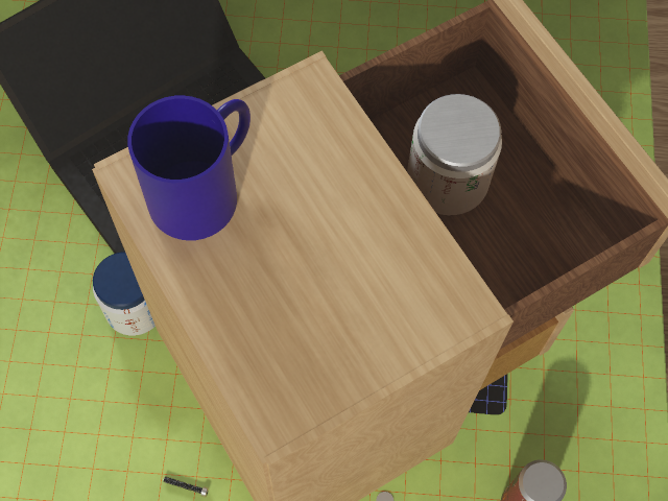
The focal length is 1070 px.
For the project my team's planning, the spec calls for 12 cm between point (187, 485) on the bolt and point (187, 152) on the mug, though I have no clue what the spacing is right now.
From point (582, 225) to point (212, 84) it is 62.3 cm.
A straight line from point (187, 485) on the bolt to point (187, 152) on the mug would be 49.9 cm long.
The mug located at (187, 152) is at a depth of 96.1 cm.
